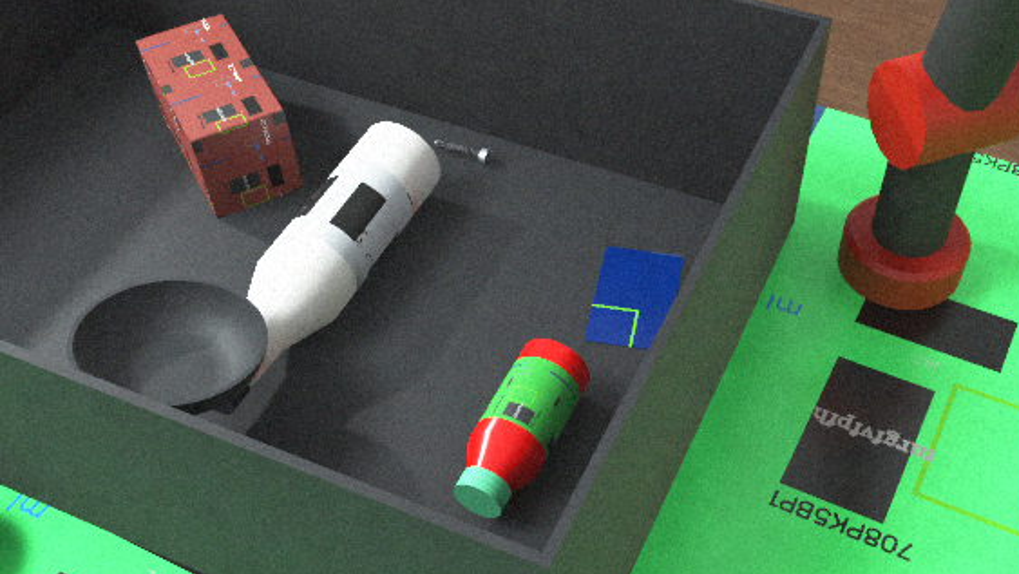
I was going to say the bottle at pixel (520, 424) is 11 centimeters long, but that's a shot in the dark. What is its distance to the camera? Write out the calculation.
Physical size ≈ 11.2 cm
Edges: (470, 510), (567, 348)
Apparent size = sqrt((567 - 470)^2 + (510 - 348)^2) = 189 px
Focal length ≈ 1170 px
Depth = focal length * physical size / apparent size = 1170 * 11.2 / 189 = 69.3 cm
